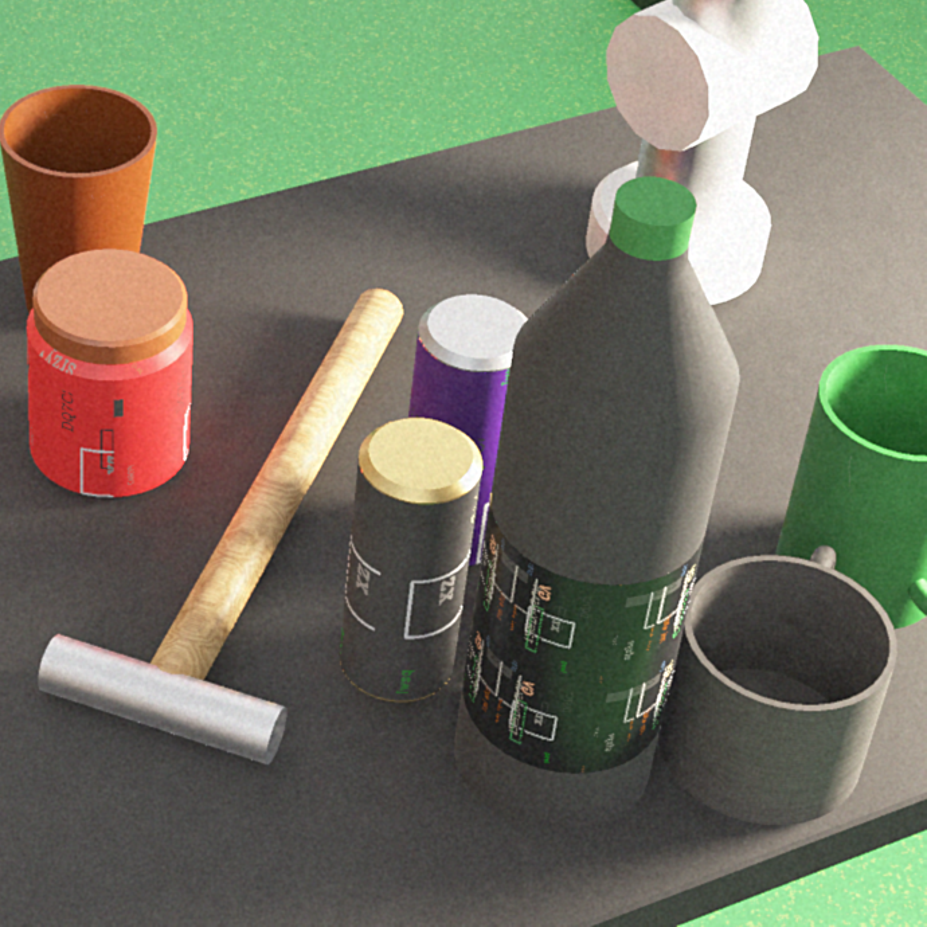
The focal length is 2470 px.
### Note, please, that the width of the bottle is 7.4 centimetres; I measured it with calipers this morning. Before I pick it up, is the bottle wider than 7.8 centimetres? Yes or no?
No

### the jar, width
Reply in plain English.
6.8 centimetres wide.

